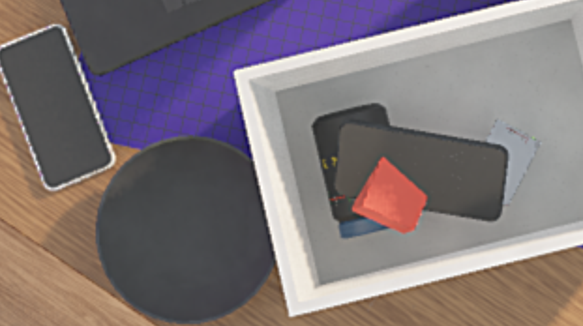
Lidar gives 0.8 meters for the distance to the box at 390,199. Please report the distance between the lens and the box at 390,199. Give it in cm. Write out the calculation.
Distance = 80.0 cm (from the question)
No estimate is needed, so the answer is 80.0 cm.
